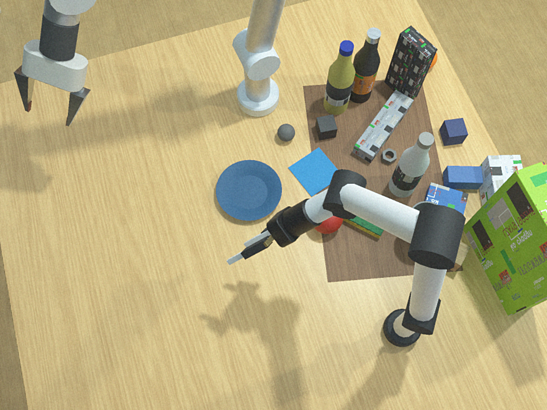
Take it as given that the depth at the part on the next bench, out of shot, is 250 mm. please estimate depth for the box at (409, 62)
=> 1294 mm
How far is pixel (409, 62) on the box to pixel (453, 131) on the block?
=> 192 mm
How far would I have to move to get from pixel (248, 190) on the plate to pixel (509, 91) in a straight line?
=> 1465 mm
